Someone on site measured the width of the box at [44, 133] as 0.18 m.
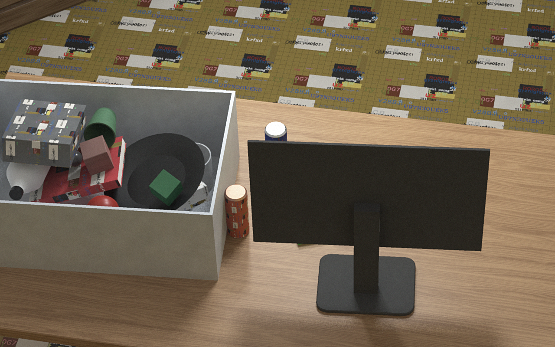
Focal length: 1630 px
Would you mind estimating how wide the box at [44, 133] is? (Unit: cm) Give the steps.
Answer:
True span ≈ 18.0 cm (as stated)
There's nothing to calculate: the width is 18.0 cm.
